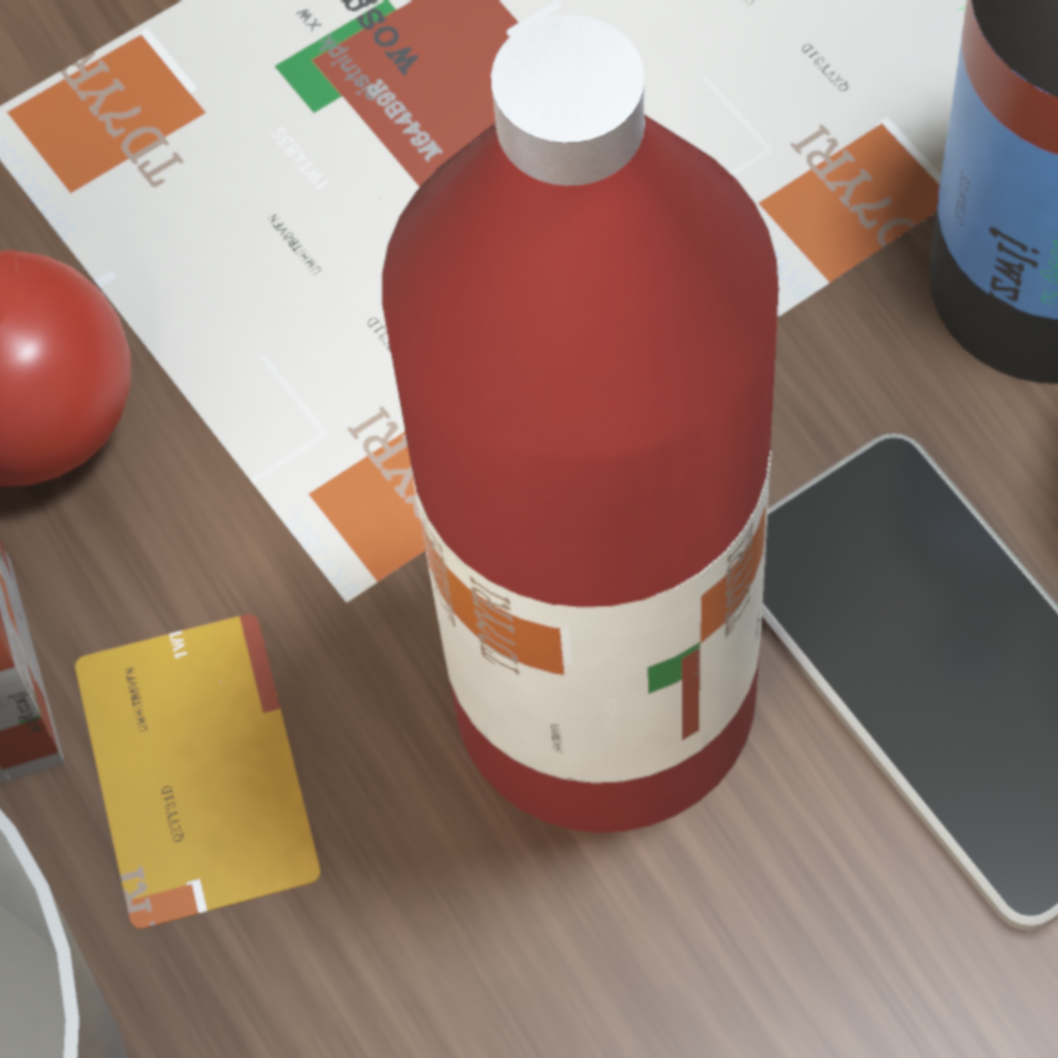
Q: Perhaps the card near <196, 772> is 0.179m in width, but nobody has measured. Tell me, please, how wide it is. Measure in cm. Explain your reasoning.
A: Distance from the camera ≈ 85.1 cm
Edges: (103, 794), (290, 747)
Size in pixels = sqrt((290 - 103)^2 + (794 - 747)^2) = 193 px
Focal length ≈ 2980 px
Real size = distance from the camera * size in pixels / focal length = 85.1 * 193 / 2980 = 5.5 cm
